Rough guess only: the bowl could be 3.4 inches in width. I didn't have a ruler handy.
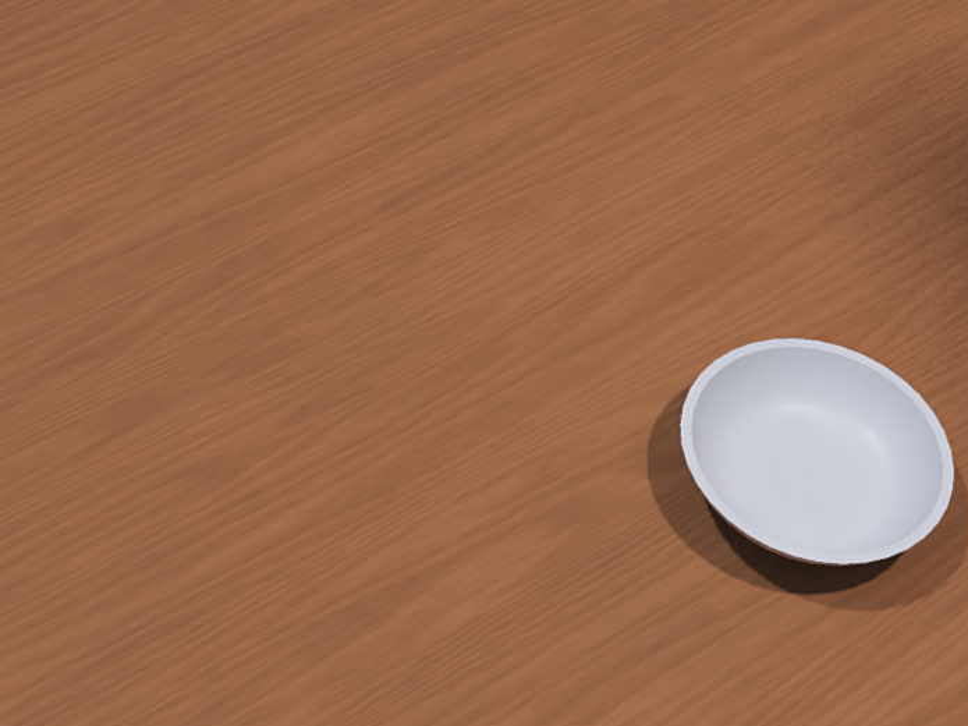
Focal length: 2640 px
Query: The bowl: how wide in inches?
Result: It's about 3 inches across.
